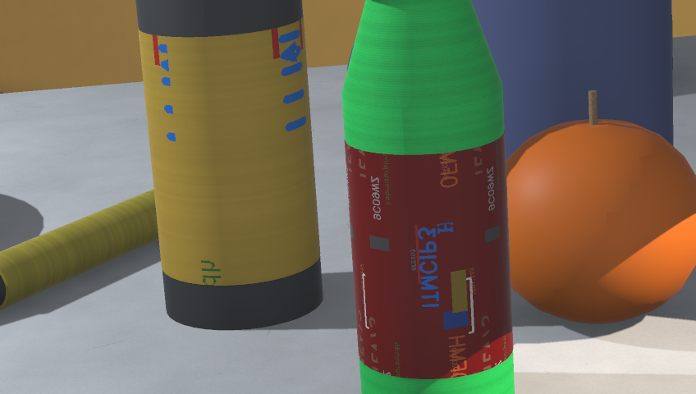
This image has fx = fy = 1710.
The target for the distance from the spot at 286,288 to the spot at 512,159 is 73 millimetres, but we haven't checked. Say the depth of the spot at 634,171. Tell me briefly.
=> That's 496 millimetres.
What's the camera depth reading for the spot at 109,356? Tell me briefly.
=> The spot at 109,356 sits about 524 millimetres away.
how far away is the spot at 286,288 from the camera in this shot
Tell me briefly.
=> That's 541 millimetres.
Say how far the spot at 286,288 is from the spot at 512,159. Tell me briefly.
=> About 83 millimetres, straight-line.
